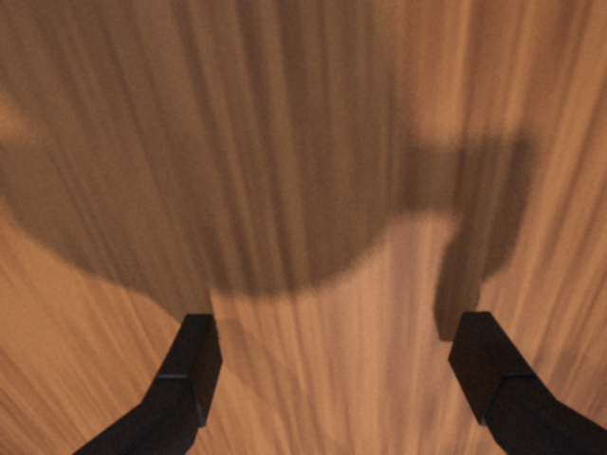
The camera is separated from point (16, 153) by 0.086 meters.
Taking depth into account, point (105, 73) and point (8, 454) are 0.208 meters apart.
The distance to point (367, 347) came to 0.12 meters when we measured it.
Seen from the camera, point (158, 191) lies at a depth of 0.091 meters.
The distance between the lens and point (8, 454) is 0.16 meters.
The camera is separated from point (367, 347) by 0.12 meters.
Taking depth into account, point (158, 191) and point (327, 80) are 0.058 meters apart.
